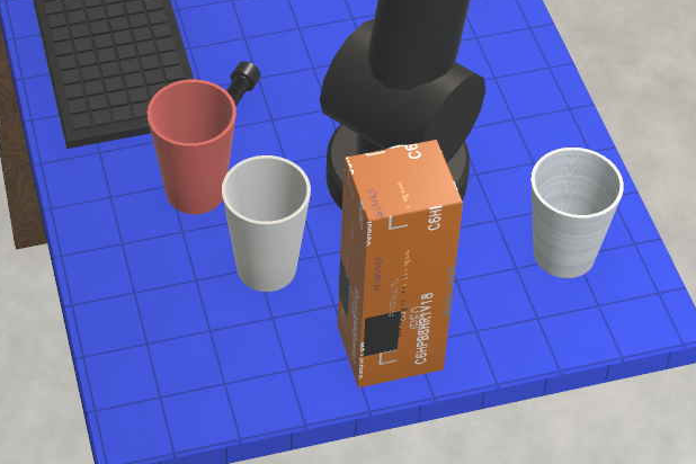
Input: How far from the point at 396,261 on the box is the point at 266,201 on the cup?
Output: I'd say 0.2 m.
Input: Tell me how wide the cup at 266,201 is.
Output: About 0.06 m.
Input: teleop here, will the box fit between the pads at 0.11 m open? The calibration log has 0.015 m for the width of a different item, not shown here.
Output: yes
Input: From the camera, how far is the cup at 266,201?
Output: Looks like 1.6 m.
